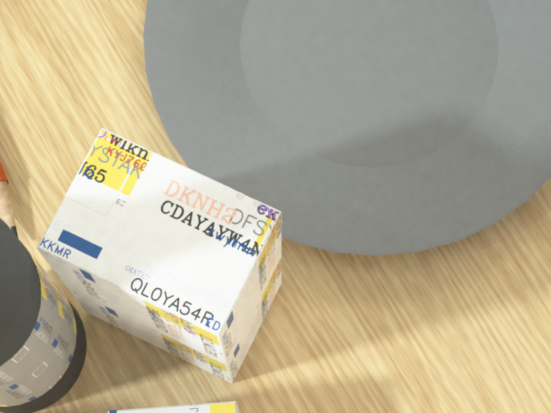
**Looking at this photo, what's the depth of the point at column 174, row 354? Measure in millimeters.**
754 mm

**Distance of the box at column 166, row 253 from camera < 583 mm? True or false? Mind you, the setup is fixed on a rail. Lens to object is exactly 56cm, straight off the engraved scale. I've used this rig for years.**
True

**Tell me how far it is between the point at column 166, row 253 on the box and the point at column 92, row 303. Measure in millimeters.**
107 mm

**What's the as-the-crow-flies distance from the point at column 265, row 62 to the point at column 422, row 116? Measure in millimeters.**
91 mm

